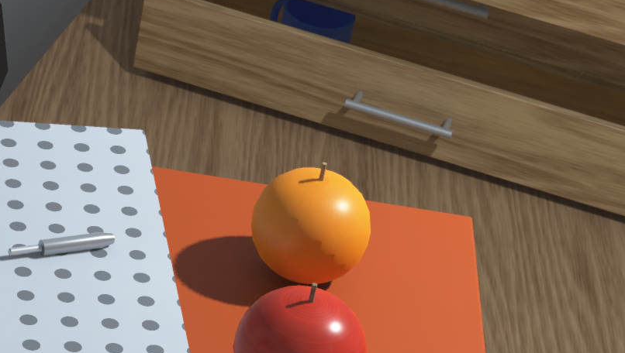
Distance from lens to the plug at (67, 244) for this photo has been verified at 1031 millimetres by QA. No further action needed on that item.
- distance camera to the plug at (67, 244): 1031 millimetres
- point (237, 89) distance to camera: 2382 millimetres
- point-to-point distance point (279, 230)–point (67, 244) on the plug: 96 millimetres
